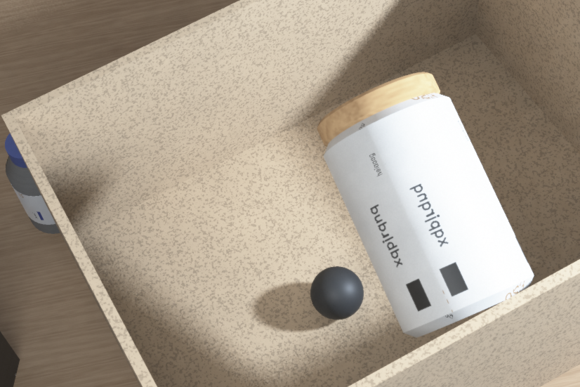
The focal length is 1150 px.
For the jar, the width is 0.085 m.
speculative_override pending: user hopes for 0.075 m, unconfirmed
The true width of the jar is 0.085 m.
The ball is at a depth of 0.836 m.
